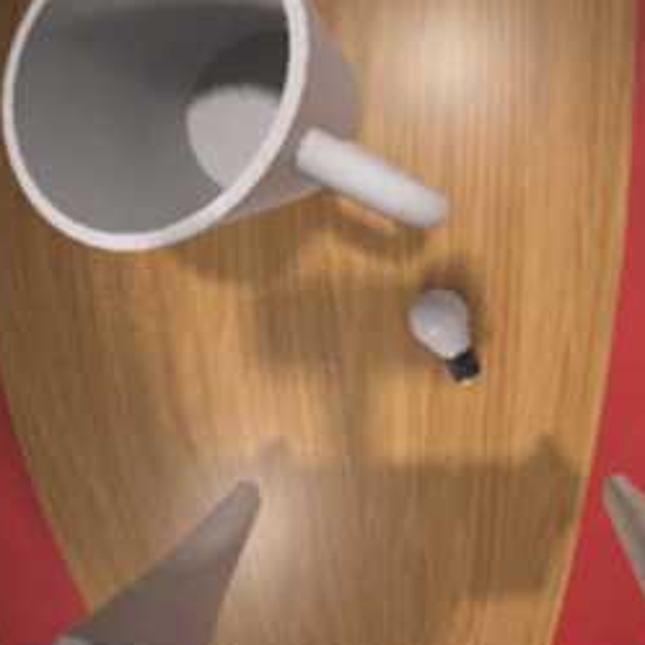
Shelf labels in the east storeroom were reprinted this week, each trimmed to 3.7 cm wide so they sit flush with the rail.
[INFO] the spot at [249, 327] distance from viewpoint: 21.1 cm.
